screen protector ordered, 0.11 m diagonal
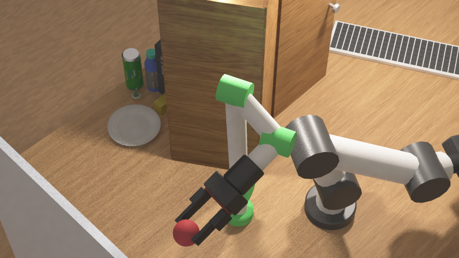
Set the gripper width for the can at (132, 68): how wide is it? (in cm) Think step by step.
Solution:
Distance ≈ 237.6 cm
Edges: (123, 70), (141, 68)
Apparent size = √((141 - 123)² + (70 - 68)²) = 18 px
Focal length ≈ 830 px
Actual size = distance × apparent size / focal length = 237.6 × 18 / 830 = 5.2 cm
